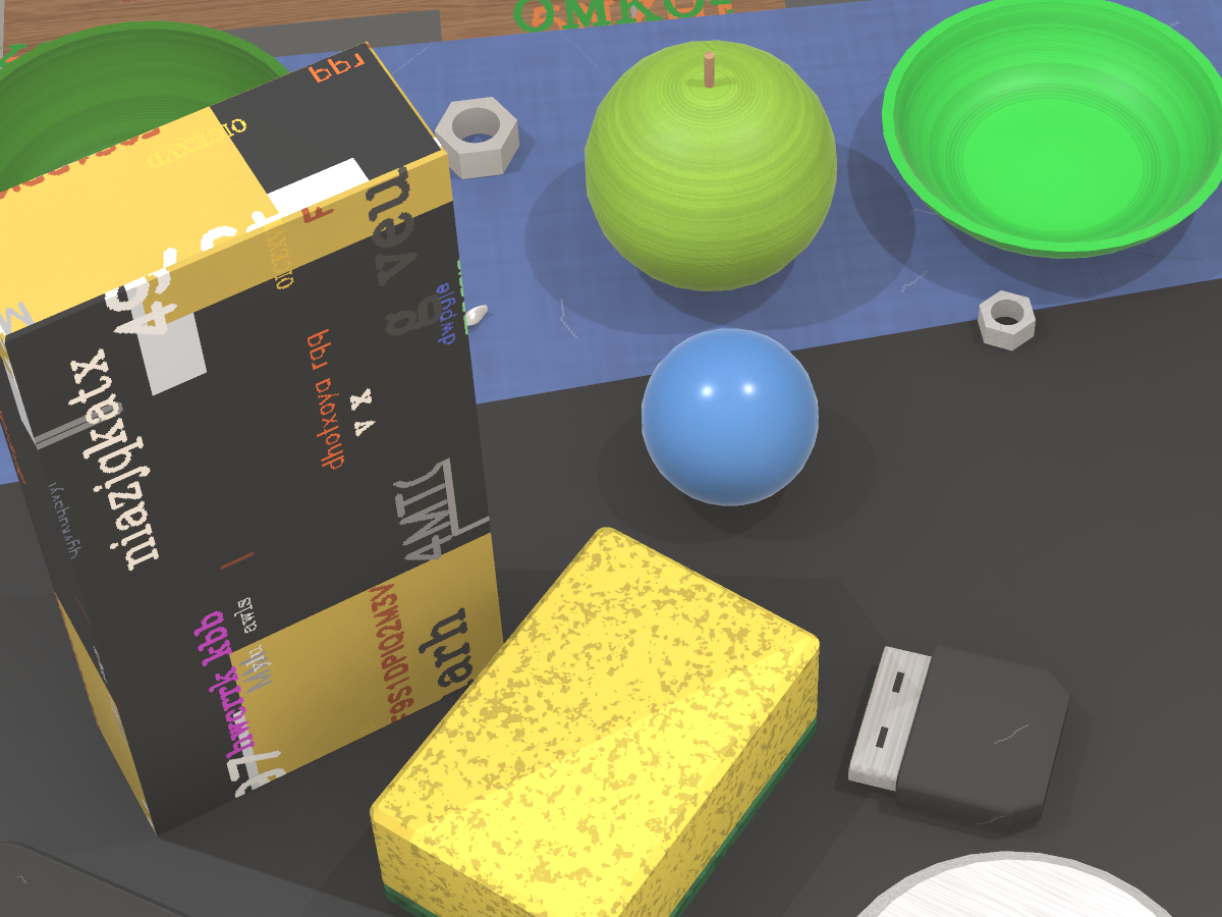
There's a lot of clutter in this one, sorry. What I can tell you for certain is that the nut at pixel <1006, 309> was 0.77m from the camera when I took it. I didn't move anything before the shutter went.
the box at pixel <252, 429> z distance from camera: 0.6m
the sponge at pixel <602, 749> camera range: 0.655m
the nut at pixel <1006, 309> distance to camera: 0.77m
